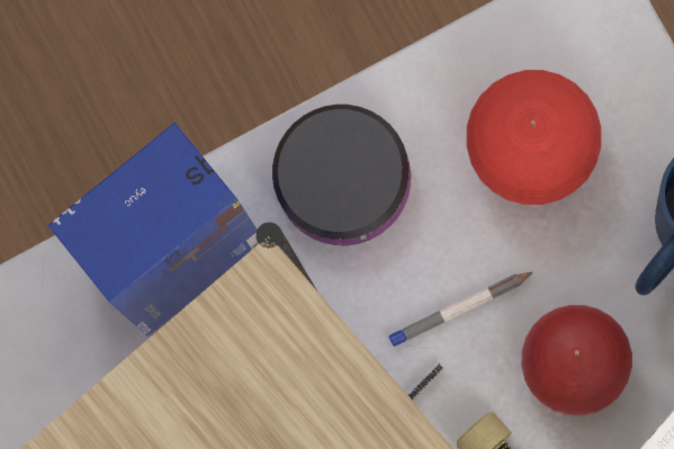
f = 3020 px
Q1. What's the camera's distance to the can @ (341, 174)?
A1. 1.9m from the camera.

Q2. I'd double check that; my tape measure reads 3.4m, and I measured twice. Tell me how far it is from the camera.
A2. You said it's 3.4m.

